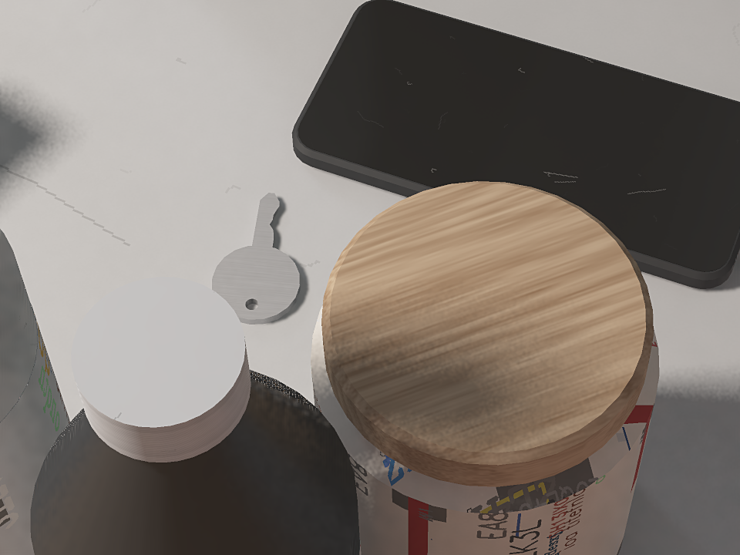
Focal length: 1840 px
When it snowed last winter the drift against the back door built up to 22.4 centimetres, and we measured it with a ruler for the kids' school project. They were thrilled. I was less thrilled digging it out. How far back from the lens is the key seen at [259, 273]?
~56.1 centimetres.
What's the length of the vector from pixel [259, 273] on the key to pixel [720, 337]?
~14 centimetres.
